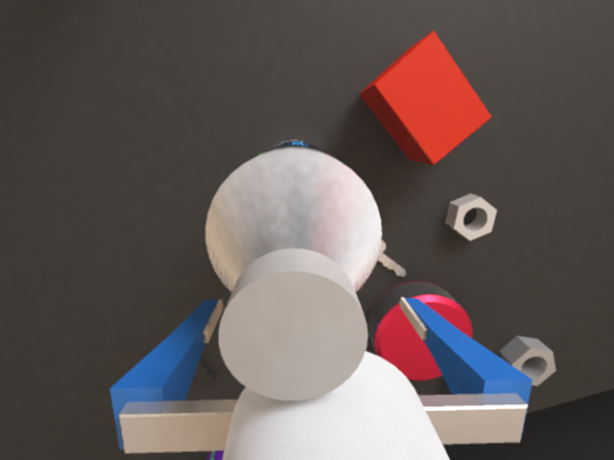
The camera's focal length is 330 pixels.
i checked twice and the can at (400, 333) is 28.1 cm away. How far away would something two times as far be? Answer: Going by the figure you gave, it's 56.2 cm.
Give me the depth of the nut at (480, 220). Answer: 28.4 cm from the camera.
